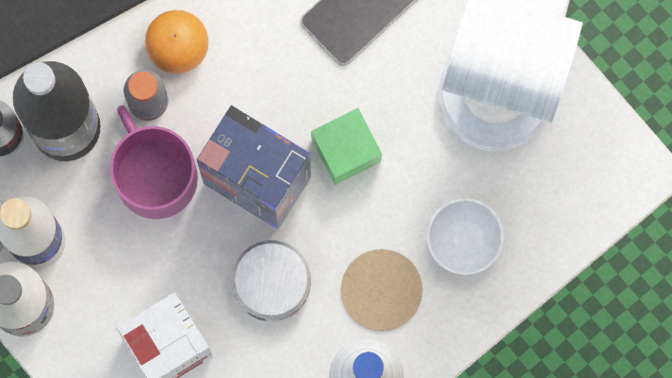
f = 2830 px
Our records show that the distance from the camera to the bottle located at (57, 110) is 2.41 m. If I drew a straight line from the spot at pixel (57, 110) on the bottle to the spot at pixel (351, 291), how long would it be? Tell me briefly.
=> 0.34 m
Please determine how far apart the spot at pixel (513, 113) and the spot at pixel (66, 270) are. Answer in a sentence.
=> I get 0.43 m.
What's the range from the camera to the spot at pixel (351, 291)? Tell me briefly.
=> 2.57 m from the camera.
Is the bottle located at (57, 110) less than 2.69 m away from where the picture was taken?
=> Yes
